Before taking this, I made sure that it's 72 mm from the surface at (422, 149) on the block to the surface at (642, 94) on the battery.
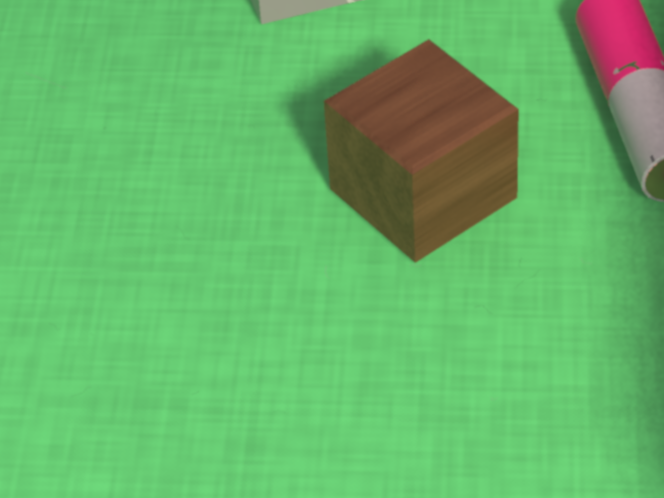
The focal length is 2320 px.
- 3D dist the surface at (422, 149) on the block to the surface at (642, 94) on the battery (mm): 72
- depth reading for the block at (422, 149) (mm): 594
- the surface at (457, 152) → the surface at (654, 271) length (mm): 62
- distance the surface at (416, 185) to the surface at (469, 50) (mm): 90
